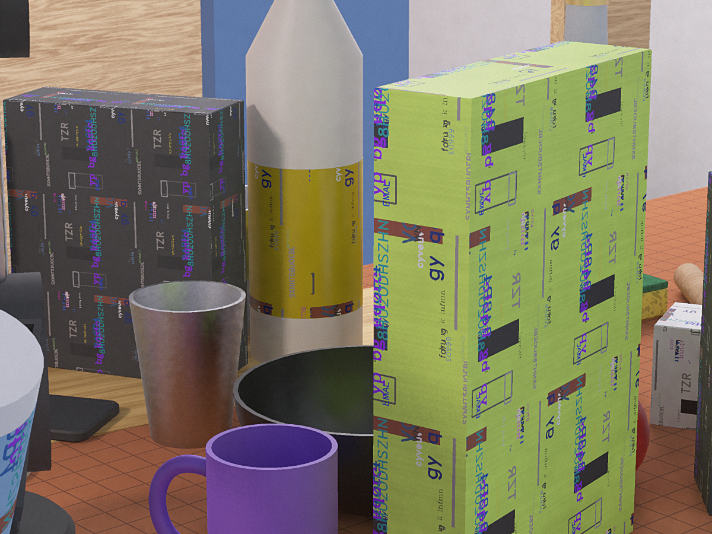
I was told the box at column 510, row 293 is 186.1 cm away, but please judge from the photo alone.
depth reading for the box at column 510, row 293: 98.4 cm
